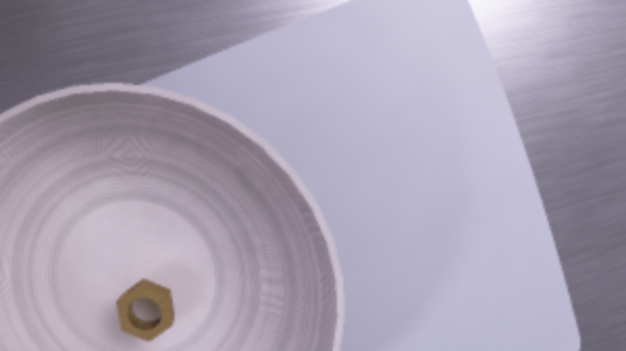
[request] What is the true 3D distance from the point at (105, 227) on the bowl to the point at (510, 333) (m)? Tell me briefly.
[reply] About 0.226 m, straight-line.
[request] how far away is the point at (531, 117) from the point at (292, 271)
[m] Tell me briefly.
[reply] The distance is about 0.153 m.
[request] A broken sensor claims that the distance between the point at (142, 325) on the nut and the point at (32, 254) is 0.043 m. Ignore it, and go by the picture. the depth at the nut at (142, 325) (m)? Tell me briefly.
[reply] Roughly 0.296 m from the viewpoint.
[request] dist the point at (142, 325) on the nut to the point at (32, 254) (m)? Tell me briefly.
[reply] ~0.066 m
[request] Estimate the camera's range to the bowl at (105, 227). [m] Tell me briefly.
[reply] Maybe 0.296 m.
